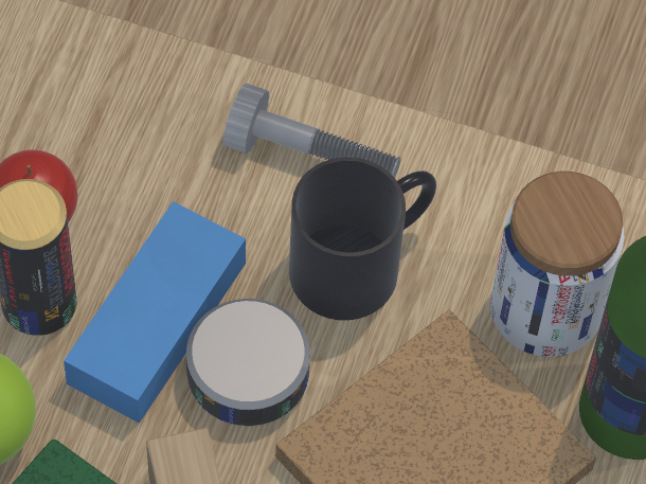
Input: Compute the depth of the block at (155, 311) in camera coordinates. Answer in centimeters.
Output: 180 cm or so.
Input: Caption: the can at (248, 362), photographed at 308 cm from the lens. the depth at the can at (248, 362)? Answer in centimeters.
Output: It's 308 cm away.
